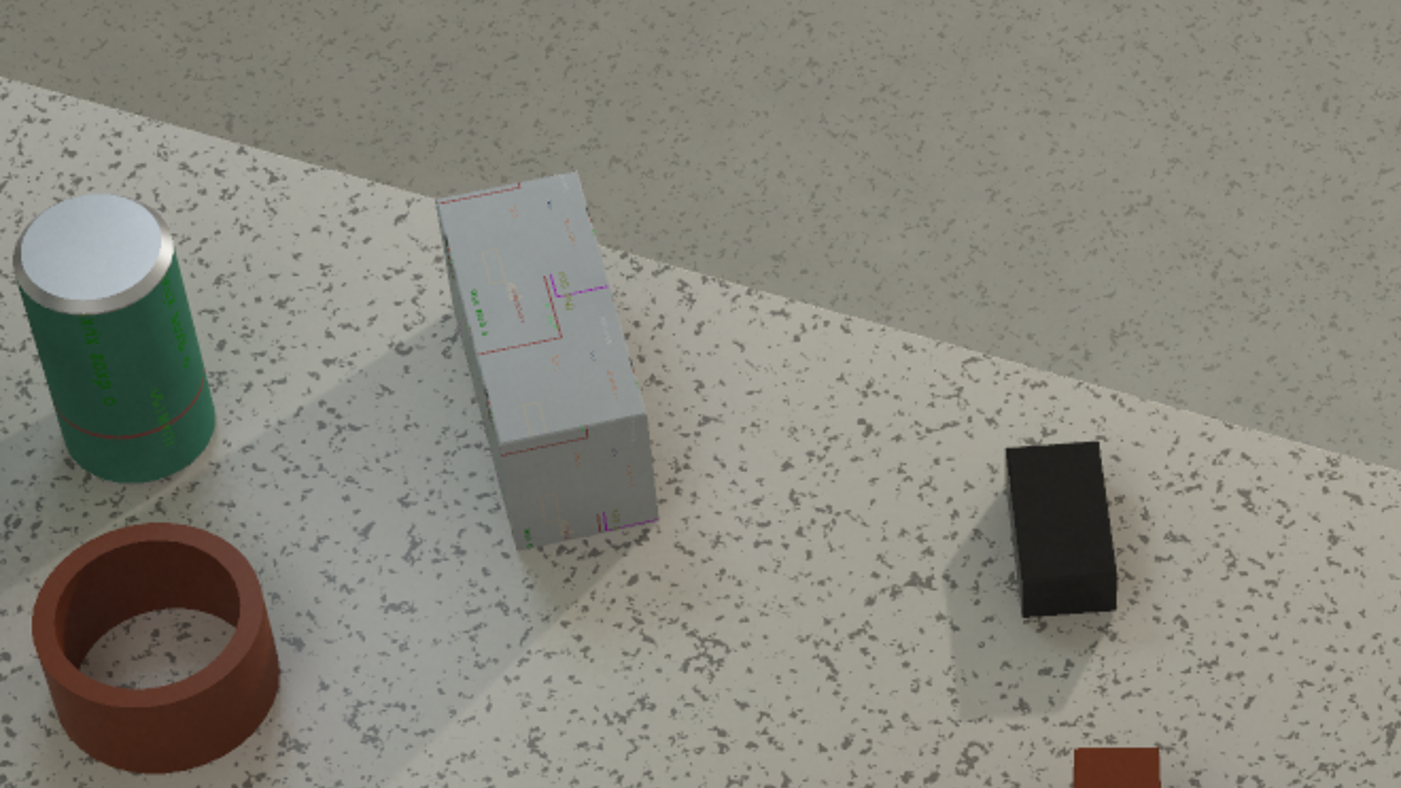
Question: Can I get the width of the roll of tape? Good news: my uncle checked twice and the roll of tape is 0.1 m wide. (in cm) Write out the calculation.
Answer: Real size: about 10.0 cm (your figure)
Answer: 10.0 cm
